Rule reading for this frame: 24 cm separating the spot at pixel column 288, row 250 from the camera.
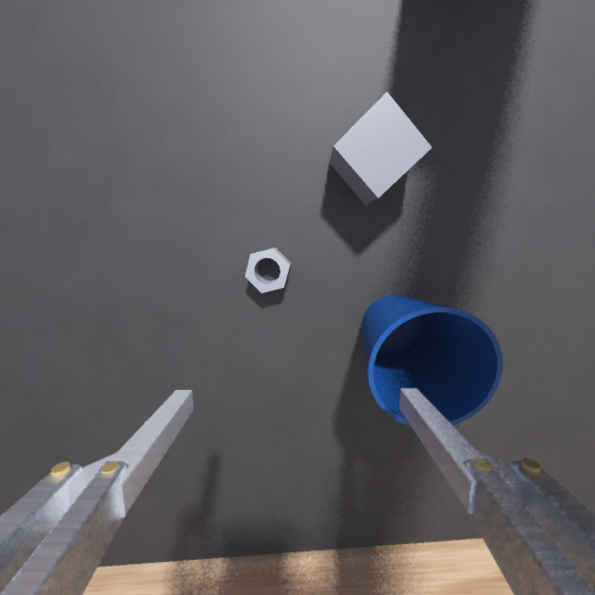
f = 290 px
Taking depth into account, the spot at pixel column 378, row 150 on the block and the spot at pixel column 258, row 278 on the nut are 12.5 cm apart.
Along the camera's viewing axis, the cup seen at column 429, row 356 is 22.3 cm out.
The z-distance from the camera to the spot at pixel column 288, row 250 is 24 cm.
